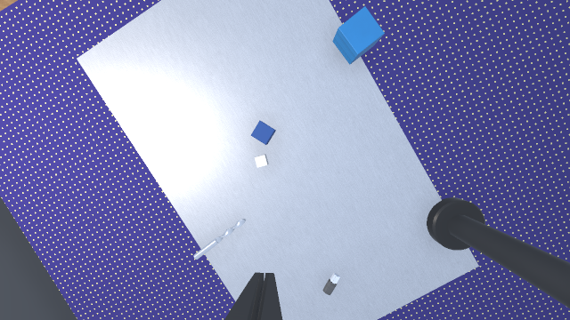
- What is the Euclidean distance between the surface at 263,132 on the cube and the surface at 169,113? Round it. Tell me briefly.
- About 18 centimetres, straight-line.
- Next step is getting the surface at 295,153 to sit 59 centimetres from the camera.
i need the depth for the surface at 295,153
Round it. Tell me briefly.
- Approximately 41 centimetres.
